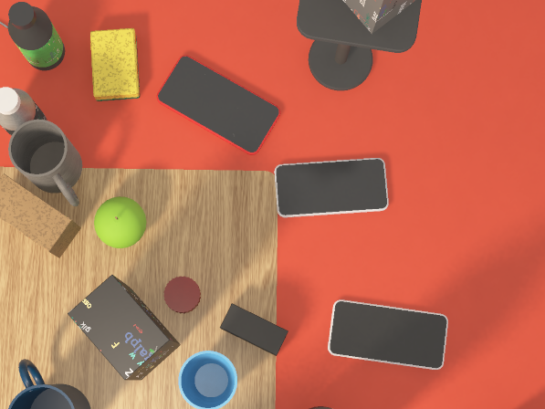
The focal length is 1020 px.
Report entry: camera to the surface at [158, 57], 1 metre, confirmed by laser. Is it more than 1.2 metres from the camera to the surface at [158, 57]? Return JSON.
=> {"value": false}
